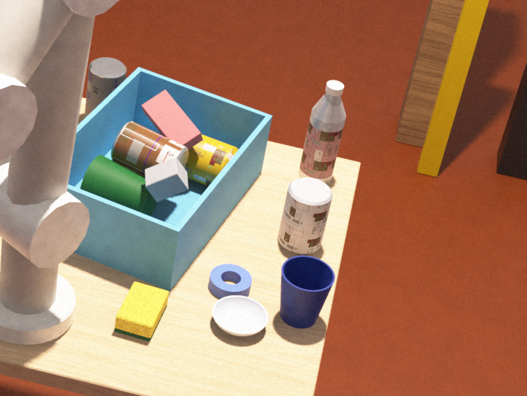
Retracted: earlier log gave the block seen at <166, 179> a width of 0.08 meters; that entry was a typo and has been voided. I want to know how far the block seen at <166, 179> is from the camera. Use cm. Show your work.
Physical span ~ 6.9 cm
Opposite edges: (146, 187), (186, 171)
Apparent span = sqrt((186 - 146)**2 + (187 - 171)**2) = 43 px
Focal length ~ 1300 px
Depth = focal length * physical span / apparent span = 1300 * 6.9 / 43 = 208.6 cm
